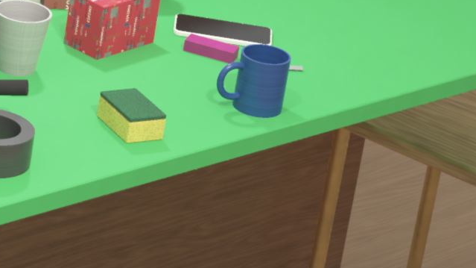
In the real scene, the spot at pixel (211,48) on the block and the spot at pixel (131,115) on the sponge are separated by 34 centimetres, point to point.
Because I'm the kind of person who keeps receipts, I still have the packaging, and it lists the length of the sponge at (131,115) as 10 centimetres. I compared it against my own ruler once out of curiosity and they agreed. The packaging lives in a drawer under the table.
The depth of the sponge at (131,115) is 378 centimetres.
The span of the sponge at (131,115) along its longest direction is 10 centimetres.
